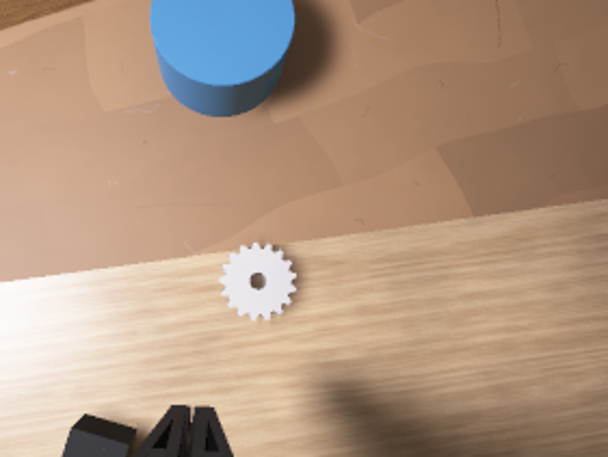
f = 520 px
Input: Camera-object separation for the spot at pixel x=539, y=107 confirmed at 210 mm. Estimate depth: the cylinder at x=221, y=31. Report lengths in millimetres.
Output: 159
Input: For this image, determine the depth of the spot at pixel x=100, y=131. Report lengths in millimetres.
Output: 177
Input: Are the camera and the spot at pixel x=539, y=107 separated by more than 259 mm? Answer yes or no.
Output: No
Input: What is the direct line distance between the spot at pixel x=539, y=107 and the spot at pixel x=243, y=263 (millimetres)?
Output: 126
